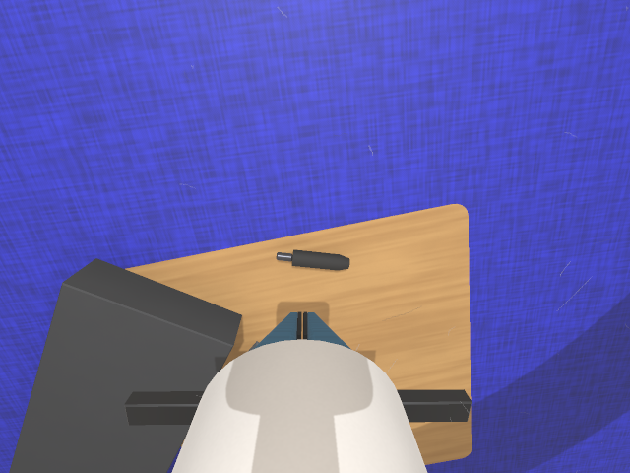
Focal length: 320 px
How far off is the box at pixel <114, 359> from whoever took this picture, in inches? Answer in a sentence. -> The camera sees the box at pixel <114, 359> at a depth of 8 inches.
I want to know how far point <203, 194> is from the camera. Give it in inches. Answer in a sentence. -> The distance between the lens and point <203, 194> is 8 inches.
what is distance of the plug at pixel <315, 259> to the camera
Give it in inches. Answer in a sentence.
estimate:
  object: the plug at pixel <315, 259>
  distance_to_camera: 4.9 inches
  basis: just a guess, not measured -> In camera coordinates, the plug at pixel <315, 259> has a depth of 8.3 inches.
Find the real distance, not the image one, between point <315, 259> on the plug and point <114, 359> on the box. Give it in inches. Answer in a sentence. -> The Euclidean distance from point <315, 259> on the plug to point <114, 359> on the box measures 5.7 inches.
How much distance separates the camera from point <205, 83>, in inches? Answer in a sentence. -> The depth of point <205, 83> is 7.1 inches.
